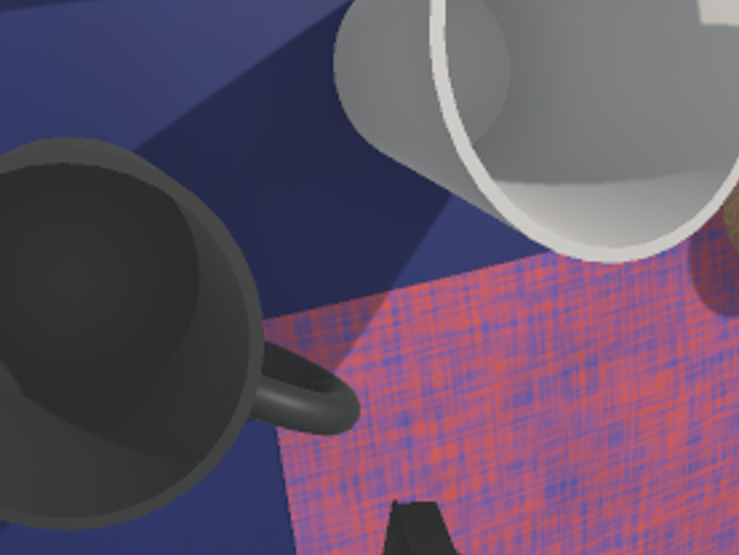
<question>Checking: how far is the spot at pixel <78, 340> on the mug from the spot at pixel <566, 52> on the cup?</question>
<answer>162 millimeters.</answer>
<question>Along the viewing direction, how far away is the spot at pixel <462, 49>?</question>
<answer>251 millimeters.</answer>
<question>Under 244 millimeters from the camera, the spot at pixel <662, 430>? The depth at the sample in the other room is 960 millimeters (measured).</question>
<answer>No.</answer>
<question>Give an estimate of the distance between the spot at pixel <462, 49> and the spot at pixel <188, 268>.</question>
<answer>106 millimeters.</answer>
